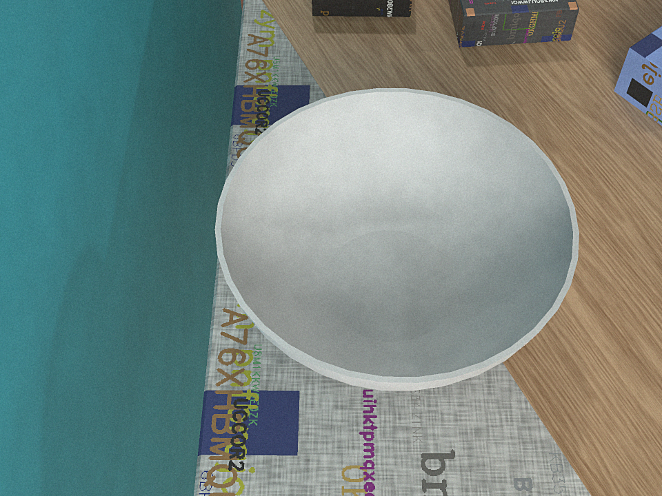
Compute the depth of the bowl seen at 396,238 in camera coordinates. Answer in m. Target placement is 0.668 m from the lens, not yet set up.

0.523 m

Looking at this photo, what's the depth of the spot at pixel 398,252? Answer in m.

0.518 m

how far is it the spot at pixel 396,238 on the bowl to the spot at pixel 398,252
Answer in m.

0.01 m

